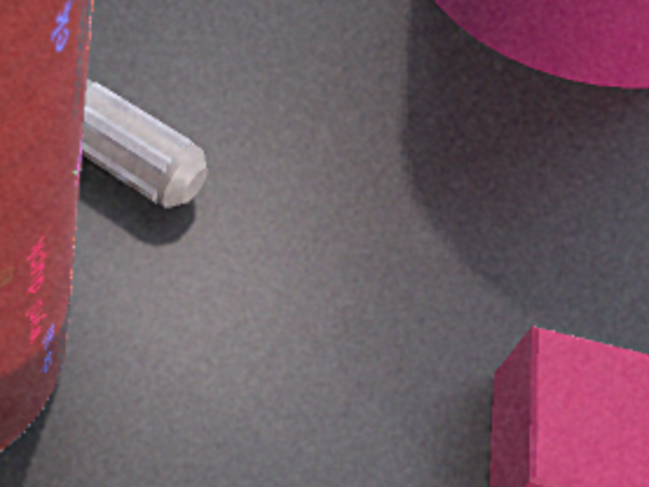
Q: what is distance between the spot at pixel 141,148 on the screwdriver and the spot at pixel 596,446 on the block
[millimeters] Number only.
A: 99
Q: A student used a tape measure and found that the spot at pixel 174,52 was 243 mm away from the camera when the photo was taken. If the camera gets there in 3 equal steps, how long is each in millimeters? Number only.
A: 81
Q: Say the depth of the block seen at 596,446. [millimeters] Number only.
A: 180
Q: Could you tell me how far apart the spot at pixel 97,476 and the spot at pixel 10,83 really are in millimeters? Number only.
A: 93
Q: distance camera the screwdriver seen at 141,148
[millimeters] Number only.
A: 203
